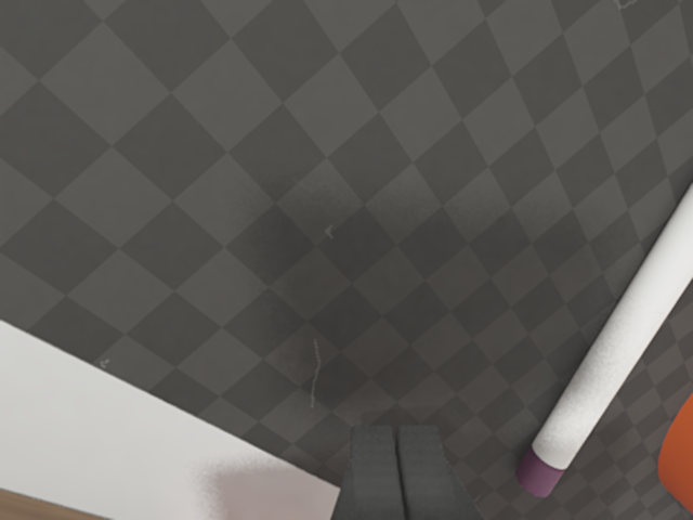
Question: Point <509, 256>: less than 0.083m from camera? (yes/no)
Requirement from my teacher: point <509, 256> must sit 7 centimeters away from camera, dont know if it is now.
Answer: No

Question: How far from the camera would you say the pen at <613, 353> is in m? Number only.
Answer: 0.116

